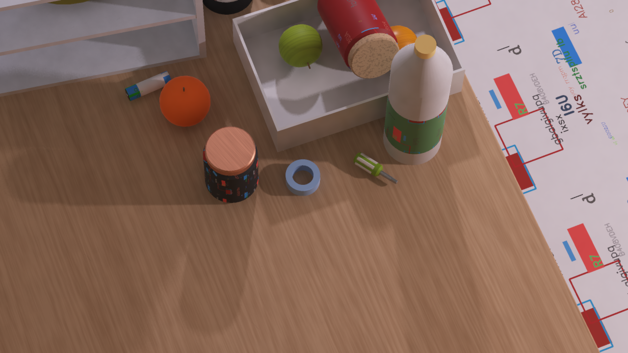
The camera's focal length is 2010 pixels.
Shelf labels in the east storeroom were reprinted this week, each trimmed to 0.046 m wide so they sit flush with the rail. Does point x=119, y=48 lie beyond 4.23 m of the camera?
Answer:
no
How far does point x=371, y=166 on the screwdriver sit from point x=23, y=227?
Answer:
0.53 m
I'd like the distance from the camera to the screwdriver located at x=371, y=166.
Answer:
3.01 m
